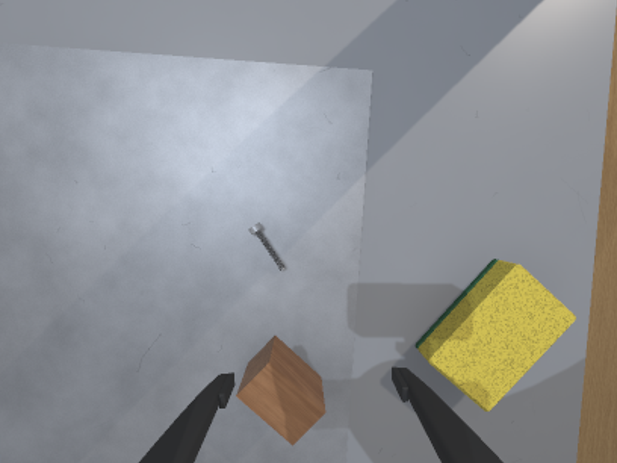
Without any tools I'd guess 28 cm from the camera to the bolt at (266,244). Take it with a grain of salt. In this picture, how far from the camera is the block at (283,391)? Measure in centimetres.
19.8cm.
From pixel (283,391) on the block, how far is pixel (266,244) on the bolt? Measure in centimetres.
9.7cm.
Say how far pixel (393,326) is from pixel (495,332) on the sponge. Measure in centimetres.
6.8cm.
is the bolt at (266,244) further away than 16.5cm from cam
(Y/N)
Y.
